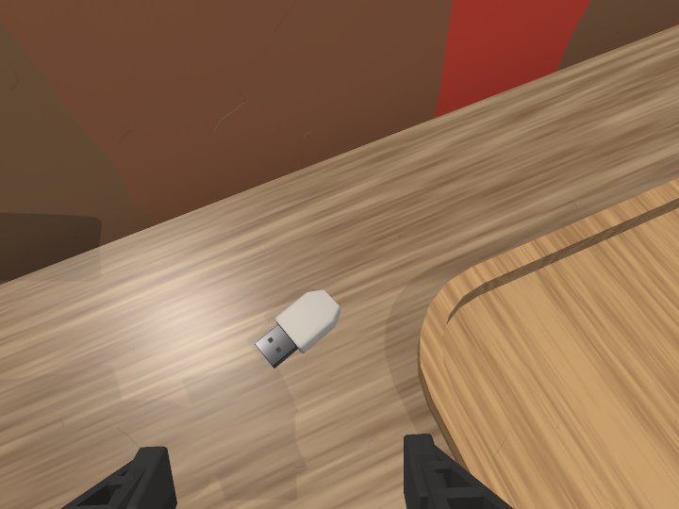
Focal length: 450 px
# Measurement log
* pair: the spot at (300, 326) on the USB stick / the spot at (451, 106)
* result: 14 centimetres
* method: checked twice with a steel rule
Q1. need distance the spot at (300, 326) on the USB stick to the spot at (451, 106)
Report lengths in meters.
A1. 0.14 metres

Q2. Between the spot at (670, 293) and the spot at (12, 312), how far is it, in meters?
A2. 0.275 metres

